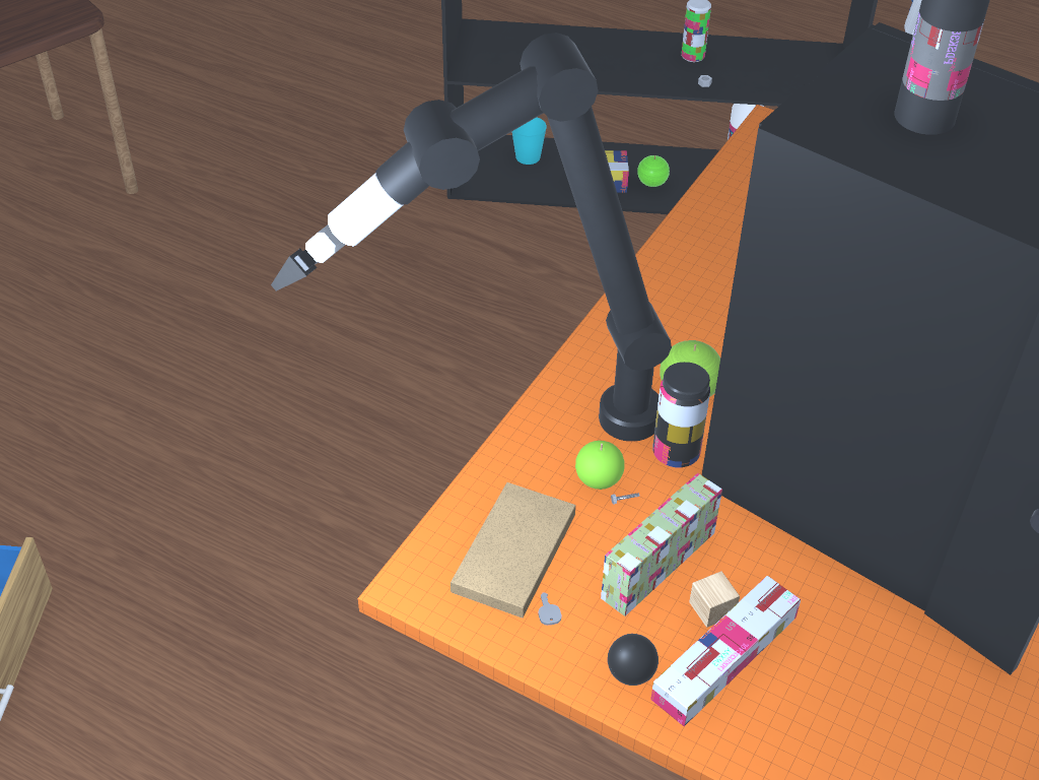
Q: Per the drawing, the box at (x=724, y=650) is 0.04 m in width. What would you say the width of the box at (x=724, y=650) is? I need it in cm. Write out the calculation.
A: Physical span ~ 4.0 cm (given)
No estimate is needed, so the answer is 4.0 cm.
